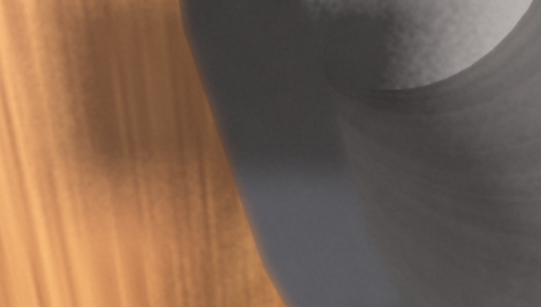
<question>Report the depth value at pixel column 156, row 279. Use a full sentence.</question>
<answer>Along the camera's viewing axis, pixel column 156, row 279 is 119 mm out.</answer>
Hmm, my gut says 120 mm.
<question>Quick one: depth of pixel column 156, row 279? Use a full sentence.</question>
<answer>The z-distance from the camera to pixel column 156, row 279 is 119 mm.</answer>
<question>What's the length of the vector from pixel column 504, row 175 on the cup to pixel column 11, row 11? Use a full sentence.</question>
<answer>The segment joining pixel column 504, row 175 on the cup and pixel column 11, row 11 has a length of 86 mm.</answer>
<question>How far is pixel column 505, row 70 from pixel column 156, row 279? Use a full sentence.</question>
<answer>The straight-line distance between pixel column 505, row 70 and pixel column 156, row 279 is 77 mm.</answer>
